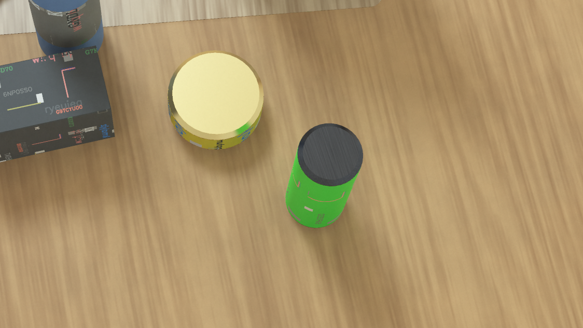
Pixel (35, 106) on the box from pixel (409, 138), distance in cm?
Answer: ~33.8 centimeters
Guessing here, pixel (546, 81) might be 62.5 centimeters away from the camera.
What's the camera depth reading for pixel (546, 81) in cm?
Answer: ~125.6 centimeters
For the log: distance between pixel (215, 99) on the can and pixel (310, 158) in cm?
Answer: ~15.1 centimeters
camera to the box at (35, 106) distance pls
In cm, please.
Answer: ~113.2 centimeters
